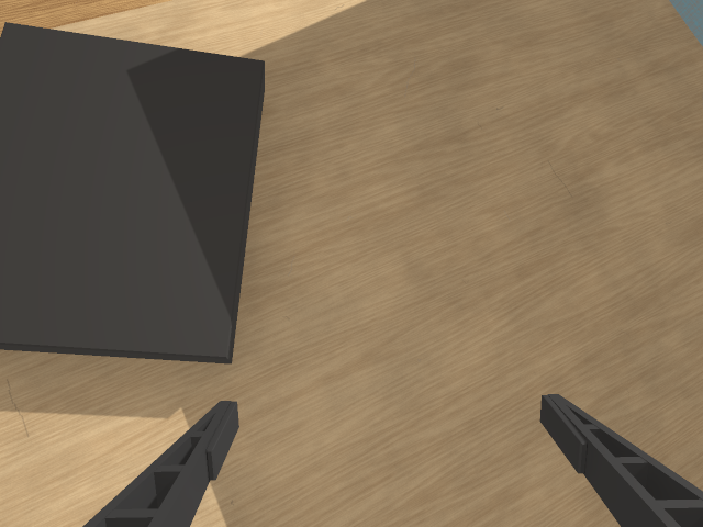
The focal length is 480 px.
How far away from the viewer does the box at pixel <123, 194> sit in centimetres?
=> 24.7
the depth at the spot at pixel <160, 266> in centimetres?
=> 24
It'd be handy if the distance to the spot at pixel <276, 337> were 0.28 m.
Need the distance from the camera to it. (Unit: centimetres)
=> 26.7
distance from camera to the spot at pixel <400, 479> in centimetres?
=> 25.5
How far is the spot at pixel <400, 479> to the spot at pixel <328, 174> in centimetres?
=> 18.1
